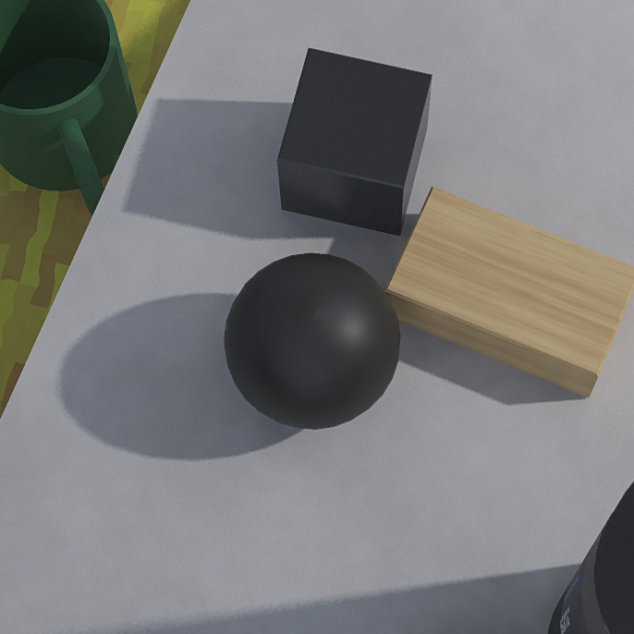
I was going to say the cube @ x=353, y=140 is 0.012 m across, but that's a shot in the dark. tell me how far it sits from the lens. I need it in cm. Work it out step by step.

True span ≈ 4.4 cm
Edges: (286, 126), (420, 156)
Apparent span = √((420 − 286)² + (156 − 126)²) = 137 px
Focal length ≈ 1780 px
Depth = focal length × true span ÷ apparent span = 1780 × 4.4 ÷ 137 = 57.2 cm
